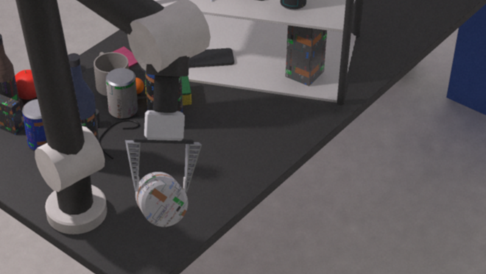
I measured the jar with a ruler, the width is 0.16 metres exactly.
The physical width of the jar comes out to 0.16 metres.
